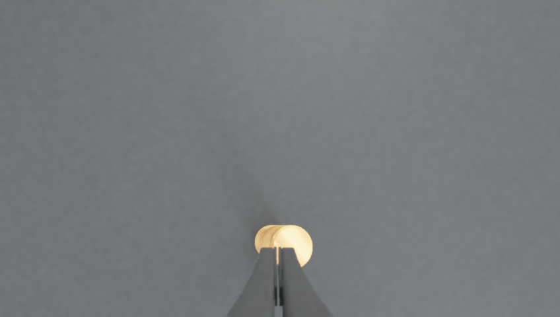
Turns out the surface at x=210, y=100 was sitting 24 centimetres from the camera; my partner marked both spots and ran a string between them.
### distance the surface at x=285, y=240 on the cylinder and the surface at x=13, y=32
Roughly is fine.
21 centimetres

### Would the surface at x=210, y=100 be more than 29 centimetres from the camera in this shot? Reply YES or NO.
NO

